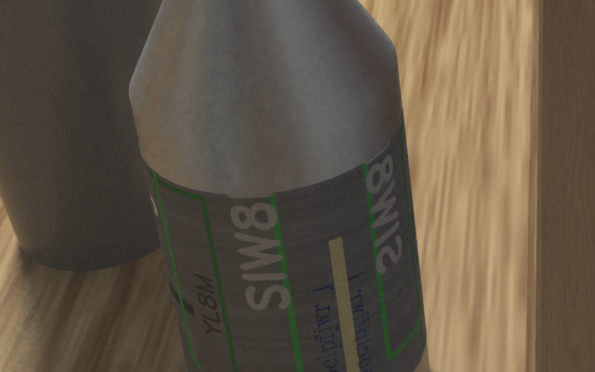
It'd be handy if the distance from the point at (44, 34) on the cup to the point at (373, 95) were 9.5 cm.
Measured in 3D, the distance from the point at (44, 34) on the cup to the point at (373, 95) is 10.1 cm.
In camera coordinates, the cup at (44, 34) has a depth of 34.8 cm.
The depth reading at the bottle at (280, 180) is 27.8 cm.
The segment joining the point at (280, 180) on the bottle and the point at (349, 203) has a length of 1.6 cm.
